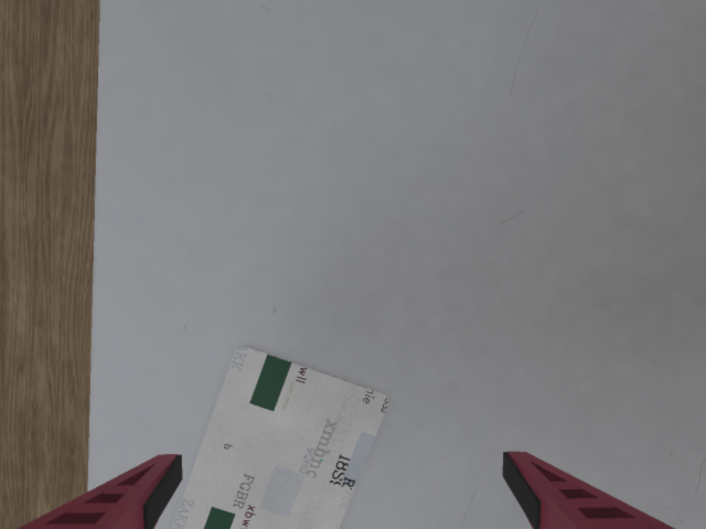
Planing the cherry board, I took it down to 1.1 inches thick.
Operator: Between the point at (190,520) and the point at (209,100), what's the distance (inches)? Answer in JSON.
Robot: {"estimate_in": 5.5}
